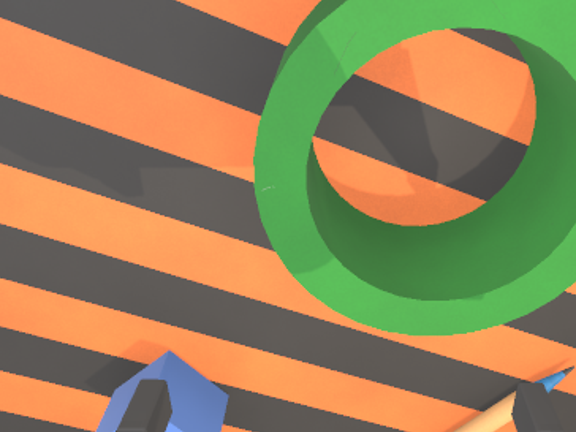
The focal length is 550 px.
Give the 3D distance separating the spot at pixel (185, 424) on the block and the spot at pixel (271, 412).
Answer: 4.8 centimeters
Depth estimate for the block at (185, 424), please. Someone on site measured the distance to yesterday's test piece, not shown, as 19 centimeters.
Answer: 21.2 centimeters
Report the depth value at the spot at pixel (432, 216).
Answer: 19.8 centimeters
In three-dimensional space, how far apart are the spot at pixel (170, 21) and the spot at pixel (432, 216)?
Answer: 10.8 centimeters
